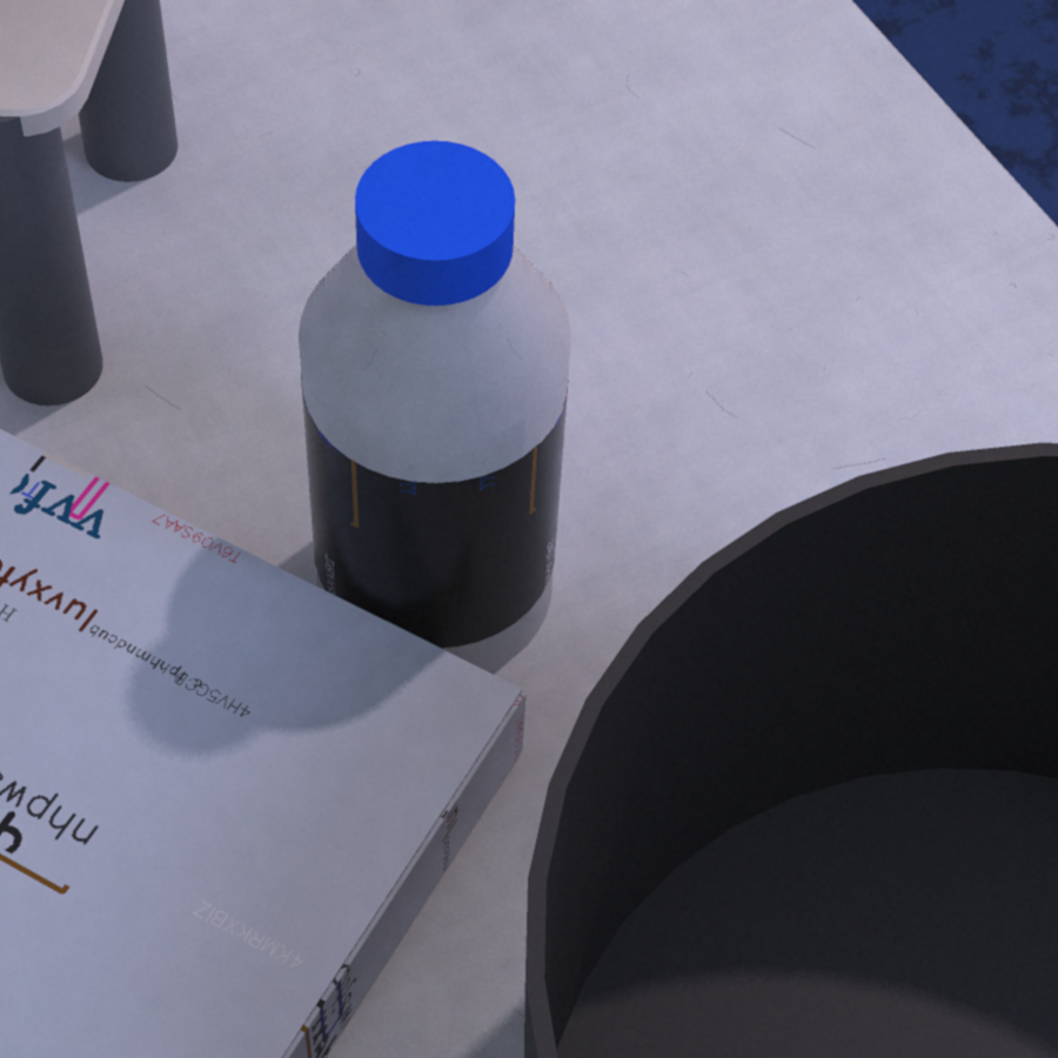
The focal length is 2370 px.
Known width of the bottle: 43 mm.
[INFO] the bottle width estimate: 43 mm
